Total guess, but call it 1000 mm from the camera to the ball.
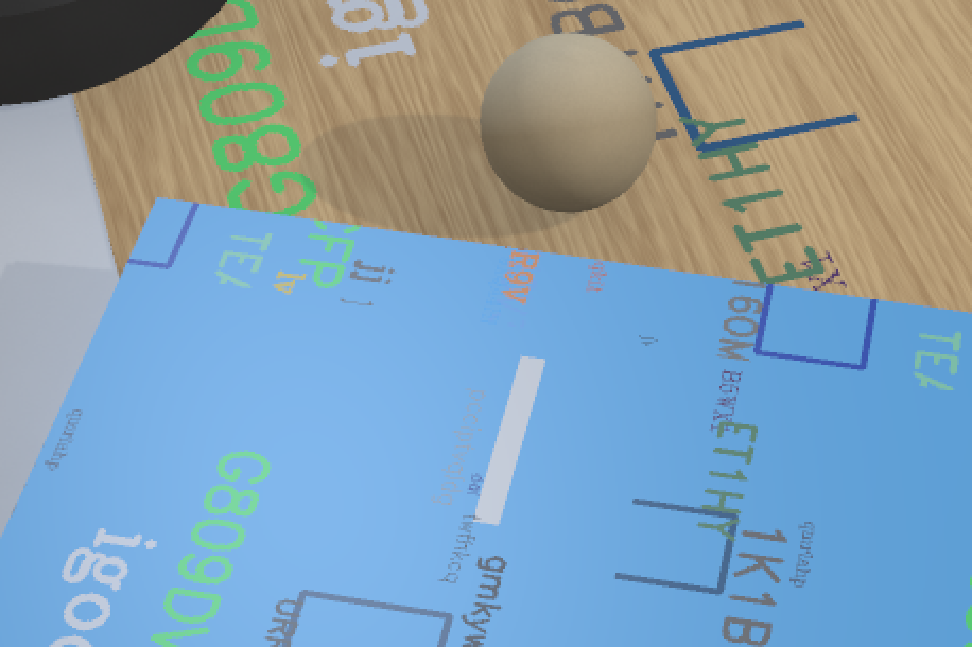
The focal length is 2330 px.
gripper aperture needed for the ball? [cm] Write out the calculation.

Depth ≈ 55.3 cm
Endpoints: (480, 123), (654, 123)
Size in the image = 654 - 480 = 174 px
Physical size = depth · size in the image / focal length = 55.3 · 174 / 2330 = 4.1 cm
